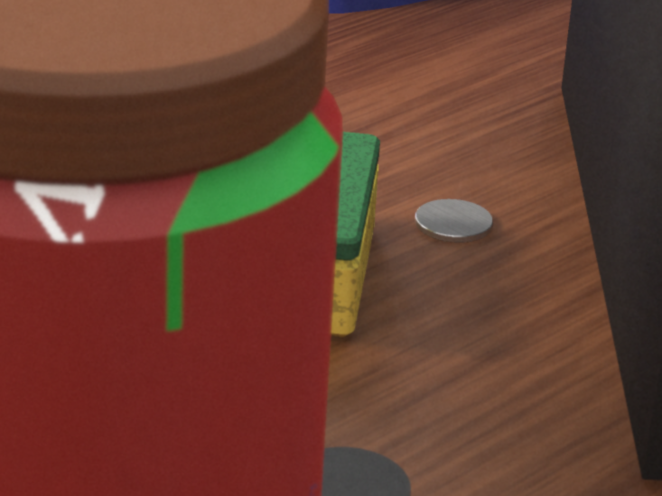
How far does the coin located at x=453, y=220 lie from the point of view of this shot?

The coin located at x=453, y=220 sits 50.6 cm from the camera.

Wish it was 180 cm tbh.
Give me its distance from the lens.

The distance from the camera to the coin located at x=453, y=220 is 50.6 cm.

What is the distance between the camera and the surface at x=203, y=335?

The surface at x=203, y=335 is at a depth of 24.3 cm.

